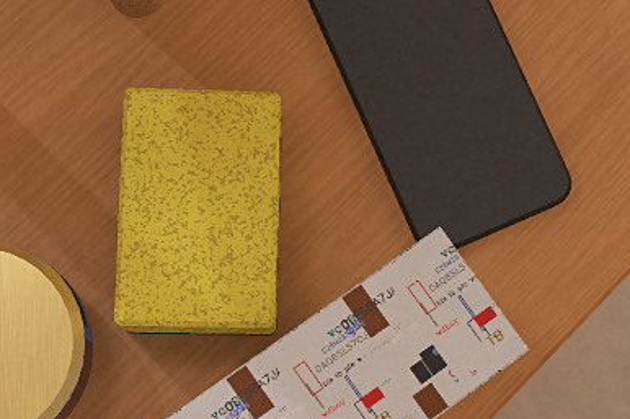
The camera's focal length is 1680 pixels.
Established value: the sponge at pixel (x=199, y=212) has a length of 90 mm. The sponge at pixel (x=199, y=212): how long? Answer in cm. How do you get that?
Actual size ≈ 9.0 cm (your figure)
So the length is 9.0 cm.
